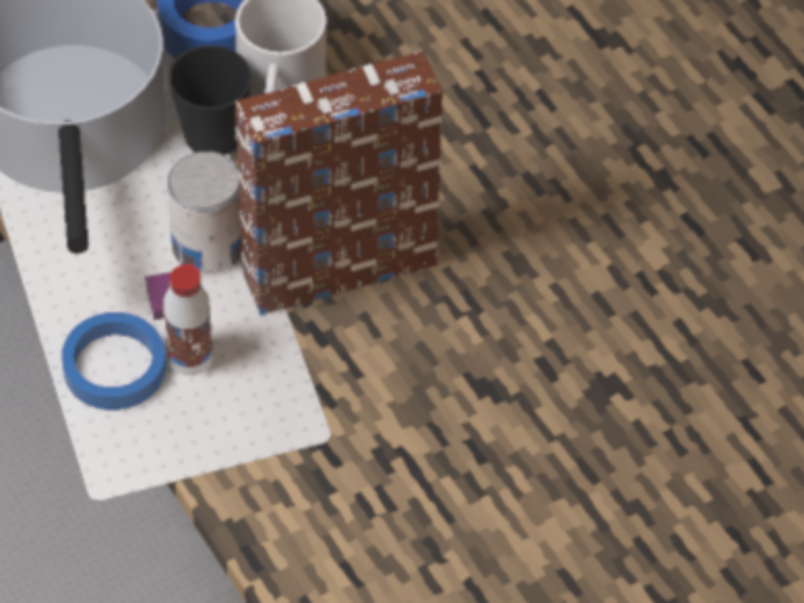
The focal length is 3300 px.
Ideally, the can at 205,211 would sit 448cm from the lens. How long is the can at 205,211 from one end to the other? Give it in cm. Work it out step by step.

Distance ≈ 322.4 cm
Edges: (201, 153), (207, 273)
Apparent span = √((207 − 201)² + (273 − 153)²) = 120 px
Real span = distance × apparent span ÷ focal length = 322.4 × 120 ÷ 3300 = 11.7 cm
